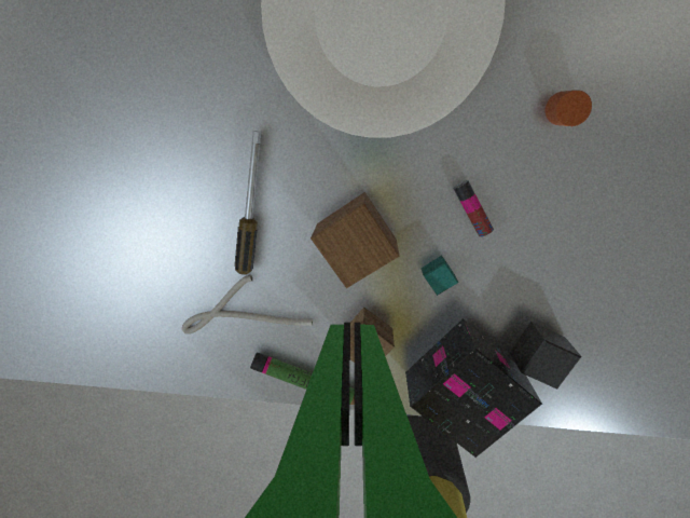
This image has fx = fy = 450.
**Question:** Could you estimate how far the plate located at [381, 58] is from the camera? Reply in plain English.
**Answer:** Along the camera's viewing axis, the plate located at [381, 58] is 35.9 centimetres out.

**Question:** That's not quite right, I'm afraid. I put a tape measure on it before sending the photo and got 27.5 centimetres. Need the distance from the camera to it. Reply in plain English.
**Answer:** Seen from the camera, the plate located at [381, 58] lies at a depth of 27.5 centimetres.

